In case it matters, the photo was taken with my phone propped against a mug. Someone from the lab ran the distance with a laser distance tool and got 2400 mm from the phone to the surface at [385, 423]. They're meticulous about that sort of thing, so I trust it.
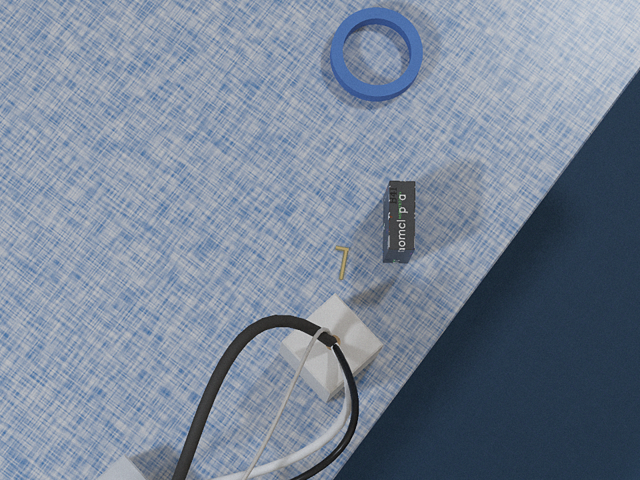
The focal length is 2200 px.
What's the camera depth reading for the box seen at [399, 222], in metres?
1.86 m.
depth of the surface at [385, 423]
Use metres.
2.4 m.
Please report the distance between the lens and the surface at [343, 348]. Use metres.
1.83 m.
